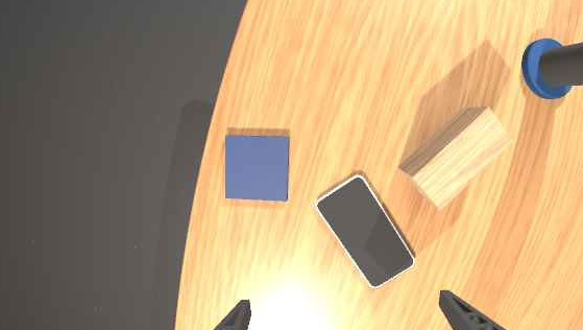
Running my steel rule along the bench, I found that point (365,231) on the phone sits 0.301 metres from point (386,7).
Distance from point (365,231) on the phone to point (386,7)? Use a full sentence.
From point (365,231) on the phone to point (386,7) it is 0.301 metres.
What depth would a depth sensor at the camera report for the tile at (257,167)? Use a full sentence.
The tile at (257,167) is at a depth of 0.448 metres.
